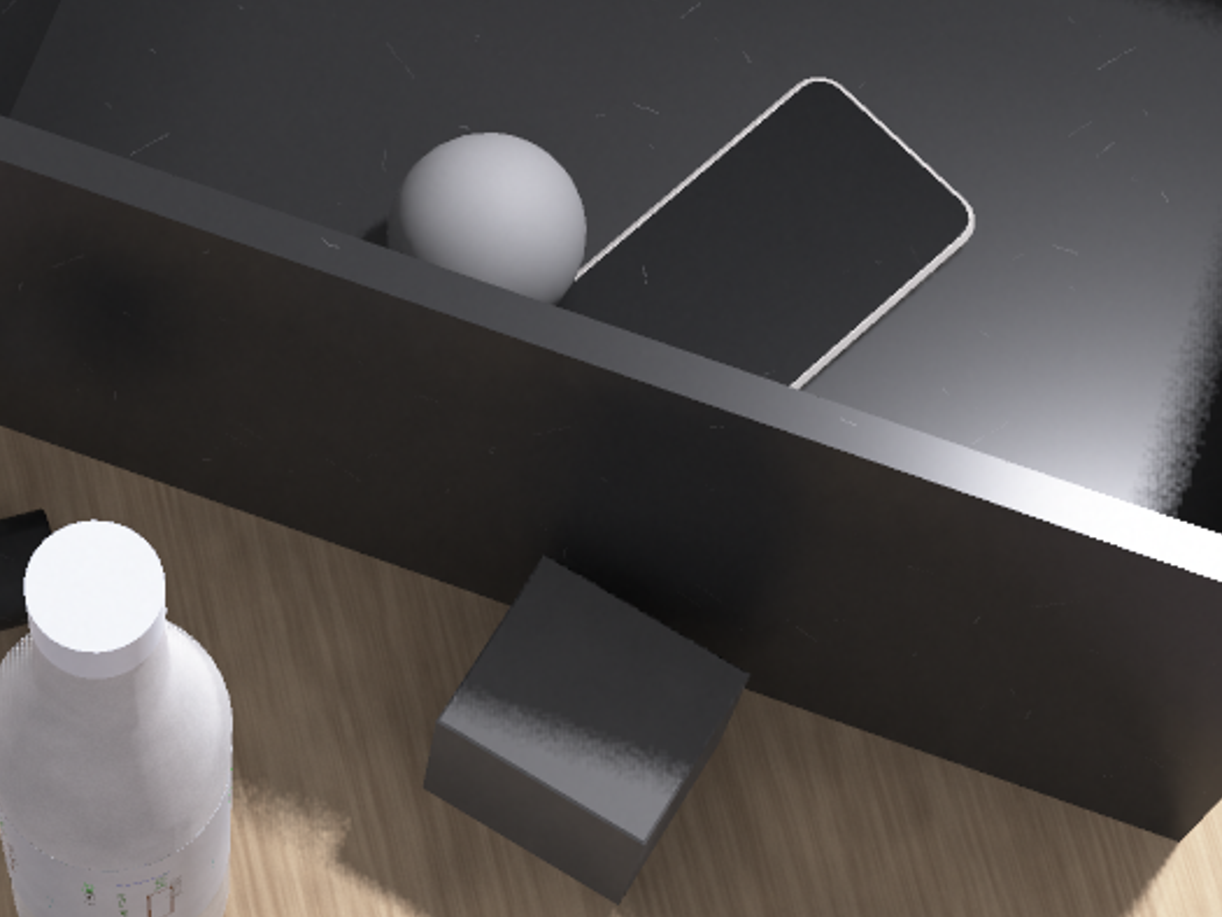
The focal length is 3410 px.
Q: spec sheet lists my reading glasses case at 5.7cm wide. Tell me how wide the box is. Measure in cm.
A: About 6.5 cm across.
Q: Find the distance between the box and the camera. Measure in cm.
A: 89.7 cm, roughly.
